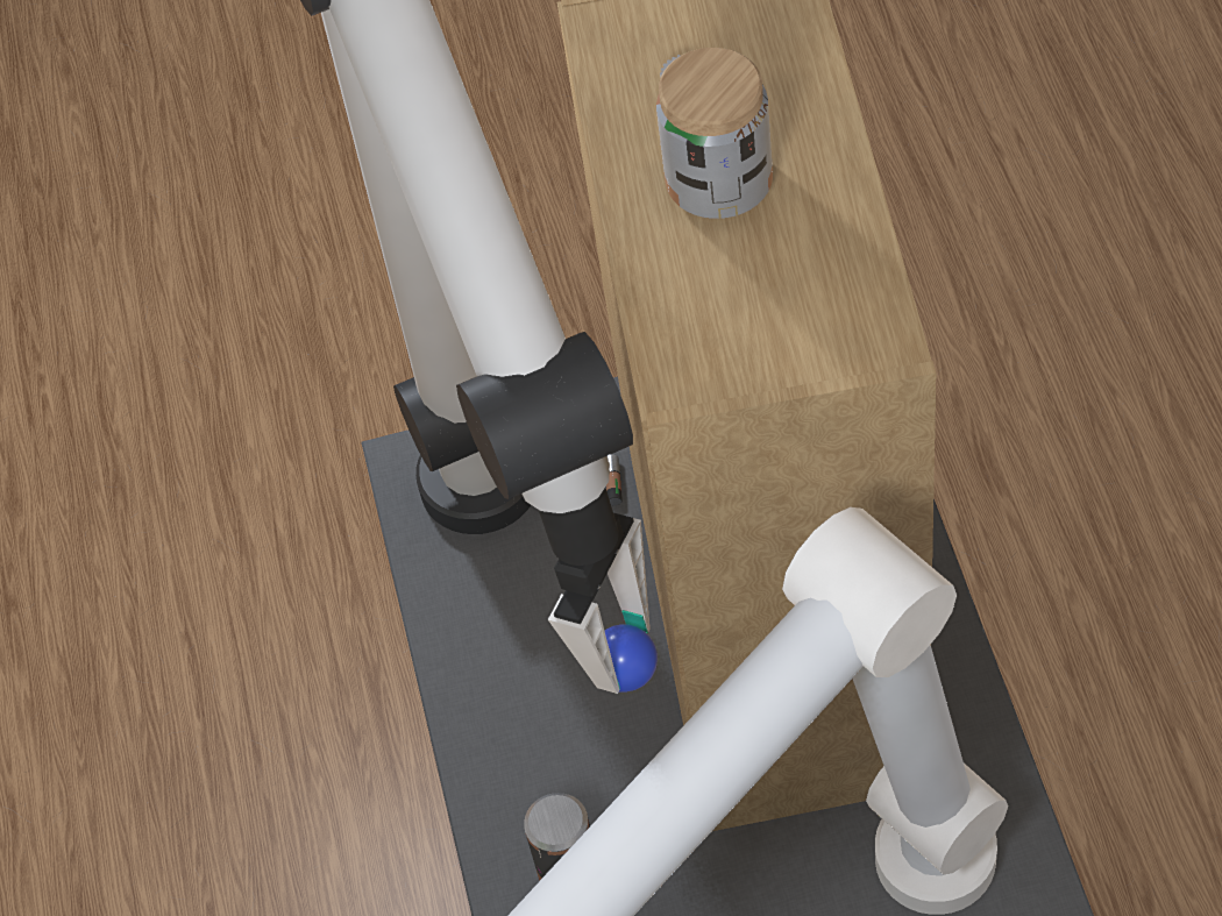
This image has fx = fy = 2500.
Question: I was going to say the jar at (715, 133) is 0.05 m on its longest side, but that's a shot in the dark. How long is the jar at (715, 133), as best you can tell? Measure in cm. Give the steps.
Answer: Depth ≈ 173.5 cm
Endpoints: (707, 47), (721, 217)
Apparent size = √((721 - 707)² + (217 - 47)²) = 171 px
True size = depth · apparent size / focal length = 173.5 · 171 / 2500 = 11.9 cm
